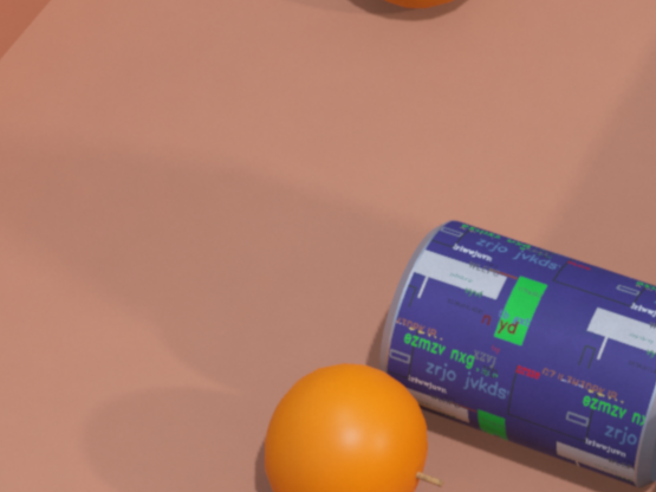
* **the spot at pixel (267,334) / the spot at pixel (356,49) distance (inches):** 6.8
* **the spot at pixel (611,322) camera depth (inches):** 29.6
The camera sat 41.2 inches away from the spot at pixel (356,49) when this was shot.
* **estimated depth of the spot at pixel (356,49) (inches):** 41.2
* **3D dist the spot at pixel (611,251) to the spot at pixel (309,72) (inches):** 7.4
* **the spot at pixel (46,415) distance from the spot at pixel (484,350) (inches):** 7.9
